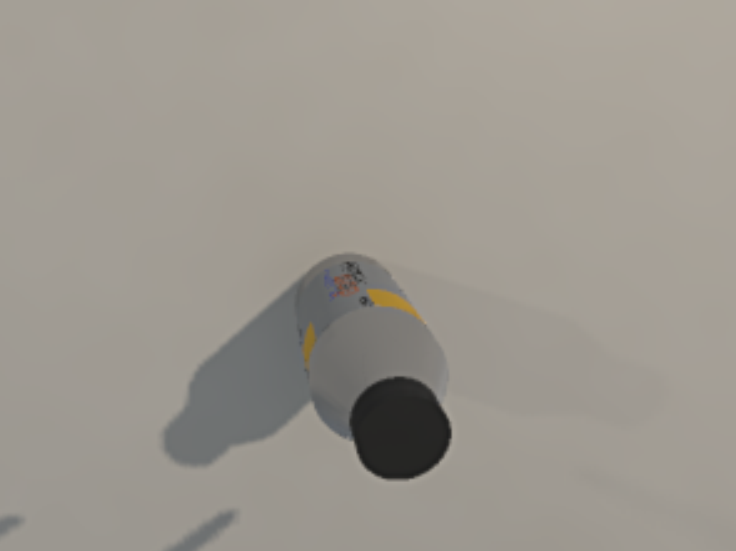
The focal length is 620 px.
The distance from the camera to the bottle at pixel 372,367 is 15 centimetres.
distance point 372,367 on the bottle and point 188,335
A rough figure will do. 9 centimetres.
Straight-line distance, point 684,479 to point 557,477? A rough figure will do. 6 centimetres.
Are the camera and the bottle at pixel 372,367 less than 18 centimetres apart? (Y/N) Y.
